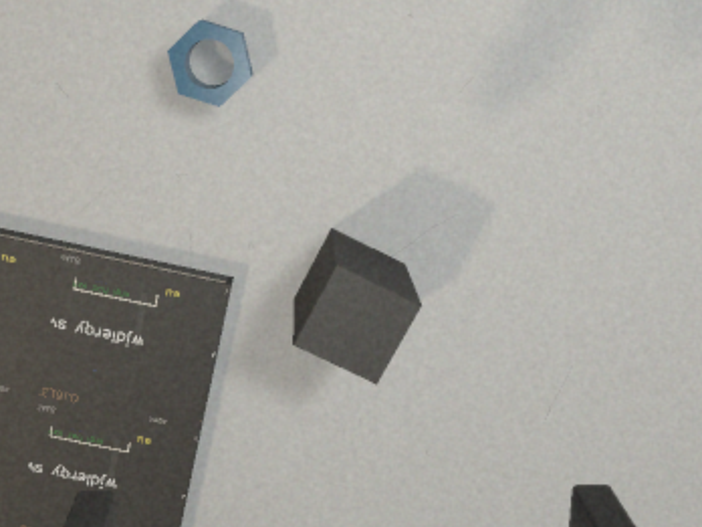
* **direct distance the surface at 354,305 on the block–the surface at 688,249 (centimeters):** 13.4
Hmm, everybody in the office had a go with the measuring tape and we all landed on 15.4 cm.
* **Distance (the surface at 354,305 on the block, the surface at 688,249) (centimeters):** 15.4
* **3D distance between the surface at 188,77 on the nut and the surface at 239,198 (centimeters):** 5.7
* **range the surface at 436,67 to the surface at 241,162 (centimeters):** 8.9
